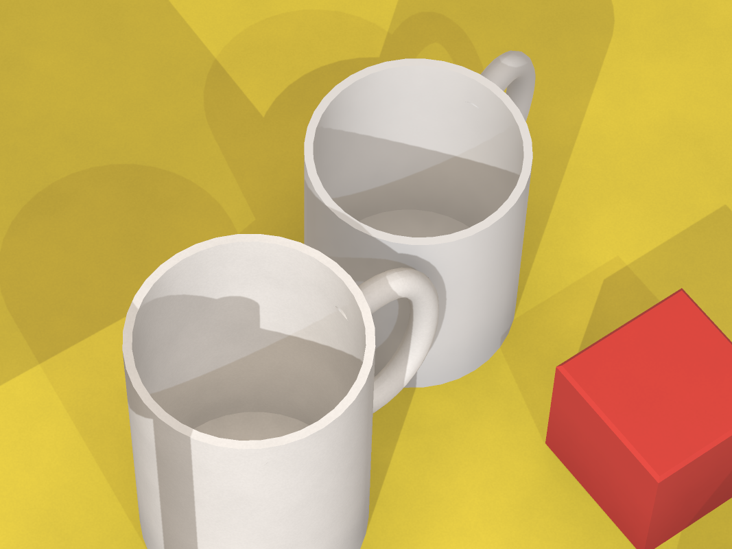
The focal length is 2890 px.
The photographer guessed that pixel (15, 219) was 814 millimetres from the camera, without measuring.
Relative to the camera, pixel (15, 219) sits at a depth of 1063 millimetres.
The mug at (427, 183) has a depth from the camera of 1048 millimetres.
